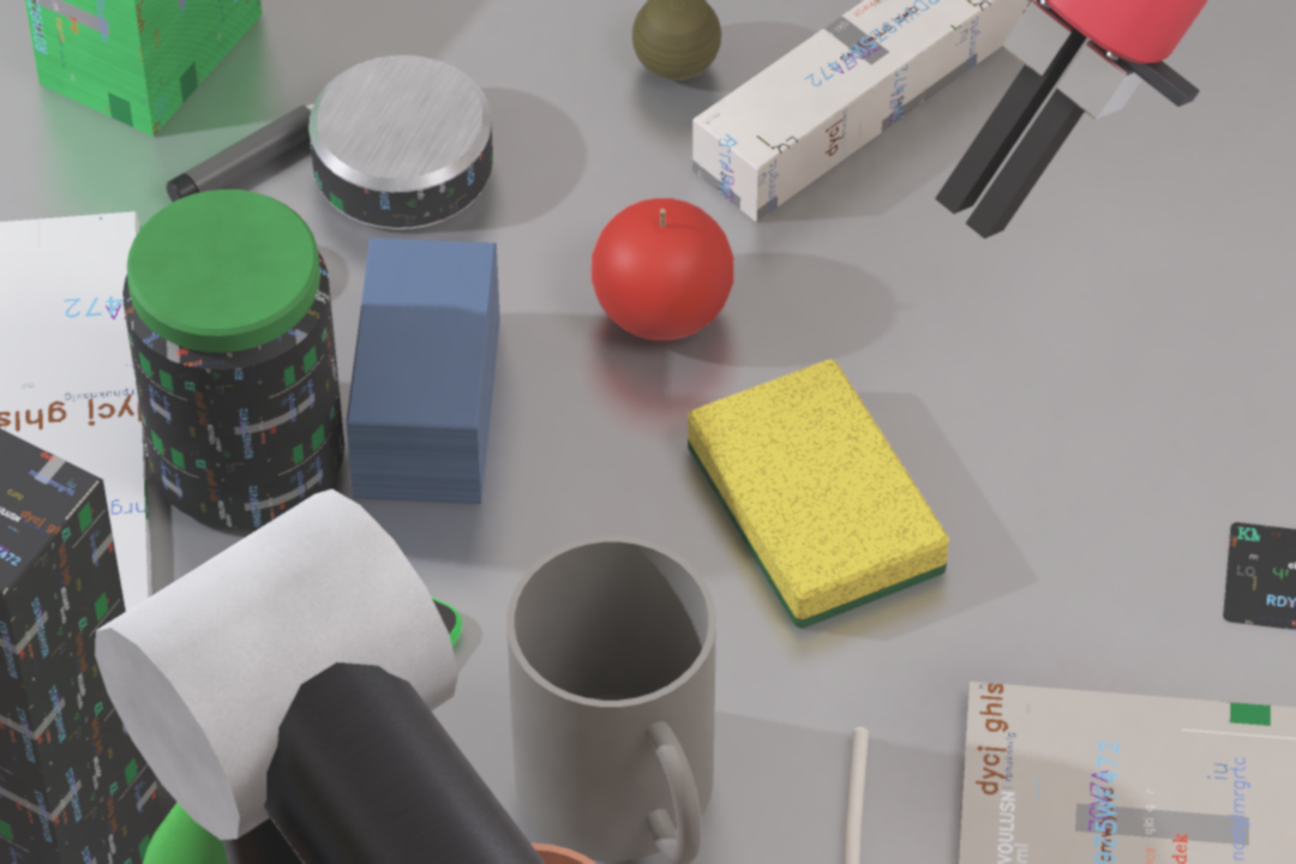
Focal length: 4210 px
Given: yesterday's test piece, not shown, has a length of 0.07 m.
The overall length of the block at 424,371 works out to 0.12 m.
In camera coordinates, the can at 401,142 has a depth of 1.94 m.
